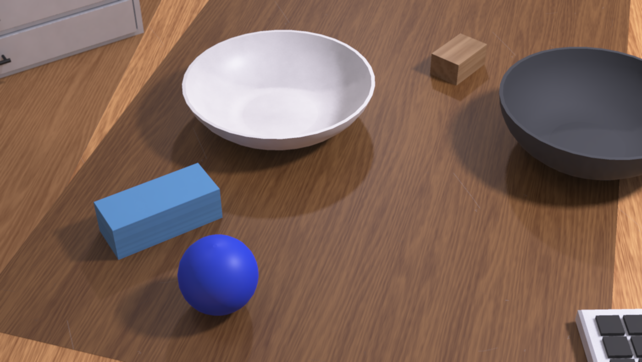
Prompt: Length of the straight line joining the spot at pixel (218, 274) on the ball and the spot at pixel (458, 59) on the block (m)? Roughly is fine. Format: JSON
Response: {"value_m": 0.37}

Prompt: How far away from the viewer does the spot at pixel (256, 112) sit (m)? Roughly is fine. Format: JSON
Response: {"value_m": 0.84}

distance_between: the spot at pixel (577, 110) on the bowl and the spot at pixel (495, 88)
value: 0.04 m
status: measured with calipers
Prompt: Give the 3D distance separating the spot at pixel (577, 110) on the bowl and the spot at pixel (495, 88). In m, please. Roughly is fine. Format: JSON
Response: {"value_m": 0.04}

